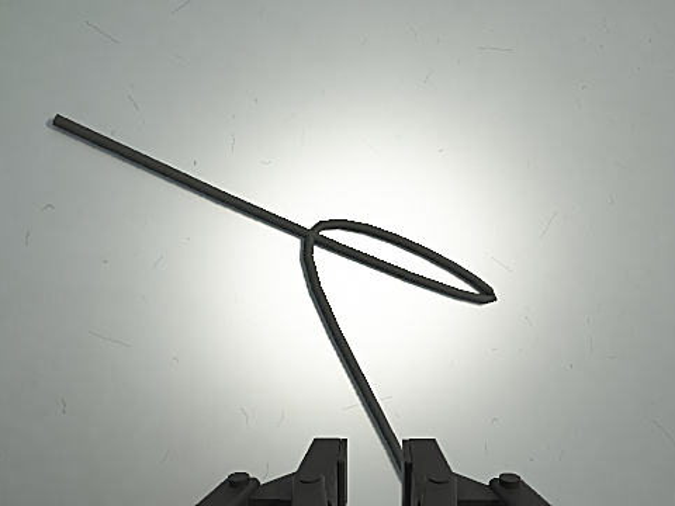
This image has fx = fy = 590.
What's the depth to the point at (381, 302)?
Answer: Roughly 254 mm from the viewpoint.
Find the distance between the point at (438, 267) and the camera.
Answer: About 268 mm from the camera.
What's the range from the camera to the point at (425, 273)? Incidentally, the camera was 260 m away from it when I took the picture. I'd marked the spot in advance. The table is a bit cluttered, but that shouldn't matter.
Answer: Roughly 265 mm. The 260 m figure must have the wrong number or unit.
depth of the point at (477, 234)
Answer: About 281 mm from the camera.
